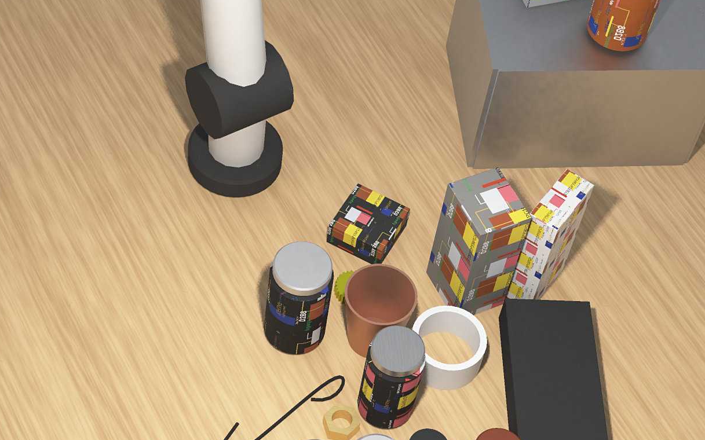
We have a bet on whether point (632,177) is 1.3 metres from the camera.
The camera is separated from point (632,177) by 2.1 metres.
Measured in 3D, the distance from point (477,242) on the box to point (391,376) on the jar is 0.2 metres.
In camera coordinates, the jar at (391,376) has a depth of 1.8 metres.
